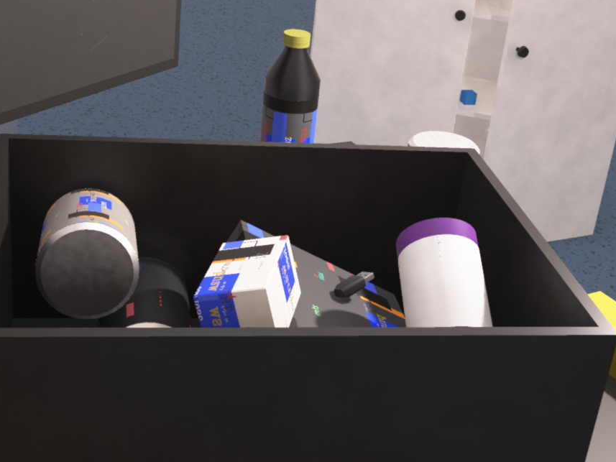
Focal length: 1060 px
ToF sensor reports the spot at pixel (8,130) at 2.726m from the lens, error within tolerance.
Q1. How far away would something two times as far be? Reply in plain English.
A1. That comes to 5.452m.

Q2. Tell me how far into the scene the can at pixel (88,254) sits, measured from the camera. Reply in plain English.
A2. In camera coordinates, the can at pixel (88,254) has a depth of 0.765m.

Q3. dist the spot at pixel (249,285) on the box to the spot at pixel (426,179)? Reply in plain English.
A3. Taking depth into account, the spot at pixel (249,285) on the box and the spot at pixel (426,179) are 0.3m apart.

